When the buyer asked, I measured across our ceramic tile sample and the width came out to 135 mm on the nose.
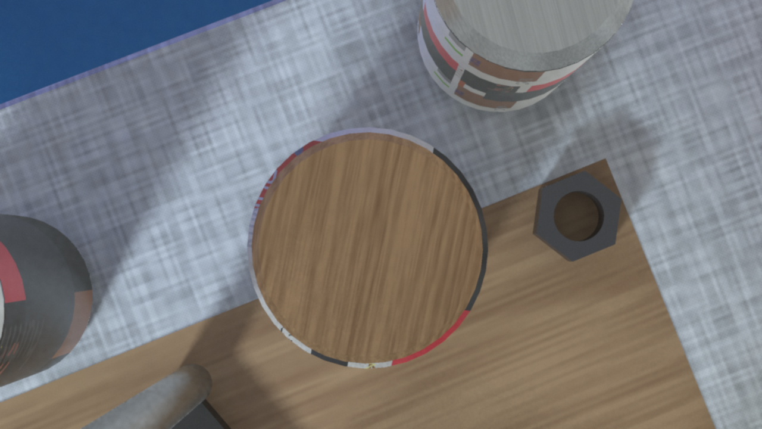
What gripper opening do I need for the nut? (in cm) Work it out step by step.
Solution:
Distance ≈ 52.5 cm
Edge pixels: (533, 234), (621, 198)
Apparent span = √((621 - 533)² + (234 - 198)²) = 95 px
Focal length ≈ 1630 px
Real span = distance × apparent span / focal length = 52.5 × 95 / 1630 = 3.1 cm
